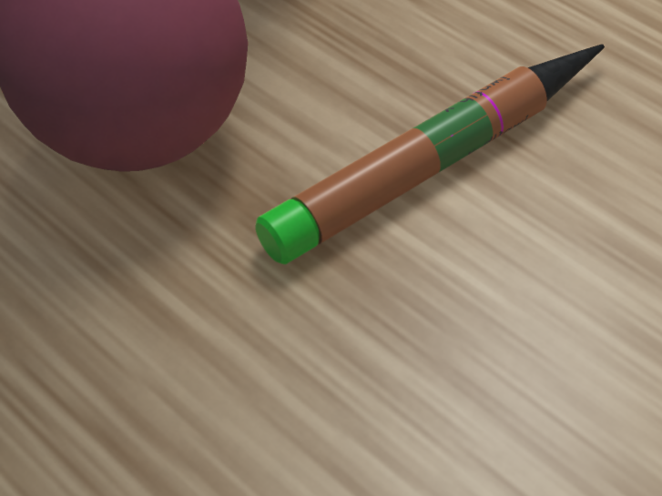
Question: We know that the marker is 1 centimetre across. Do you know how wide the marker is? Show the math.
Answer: Actual span = 1.0 cm (as stated)
There's nothing to calculate: the width is 1.0 cm.
